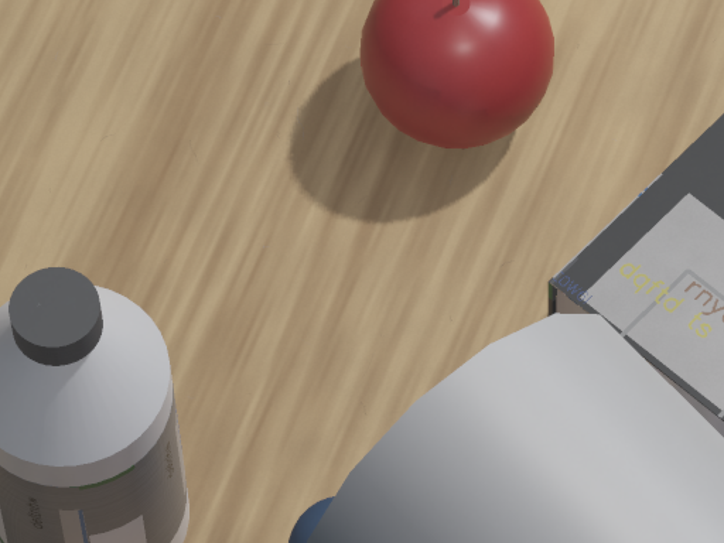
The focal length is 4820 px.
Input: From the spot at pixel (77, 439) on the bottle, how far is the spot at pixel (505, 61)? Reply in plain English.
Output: The 3D distance between the spot at pixel (77, 439) on the bottle and the spot at pixel (505, 61) comes to 23.7 centimetres.
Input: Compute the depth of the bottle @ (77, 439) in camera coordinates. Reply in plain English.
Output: Relative to the camera, the bottle @ (77, 439) sits at a depth of 159.5 centimetres.
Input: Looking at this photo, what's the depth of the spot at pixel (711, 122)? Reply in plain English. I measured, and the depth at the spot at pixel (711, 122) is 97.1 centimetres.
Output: The spot at pixel (711, 122) sits 97.1 centimetres from the camera.
